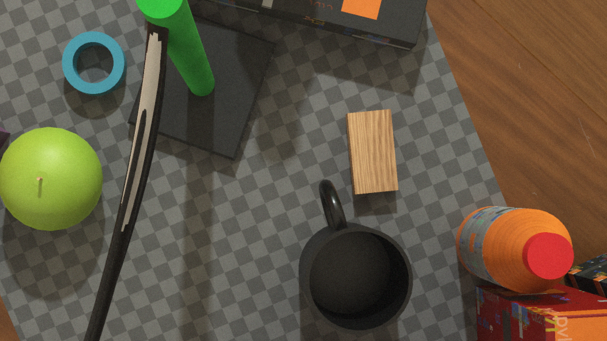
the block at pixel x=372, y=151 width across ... 3.5 cm.
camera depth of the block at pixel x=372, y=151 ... 81.8 cm.
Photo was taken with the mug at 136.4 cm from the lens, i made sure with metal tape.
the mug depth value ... 136.4 cm.
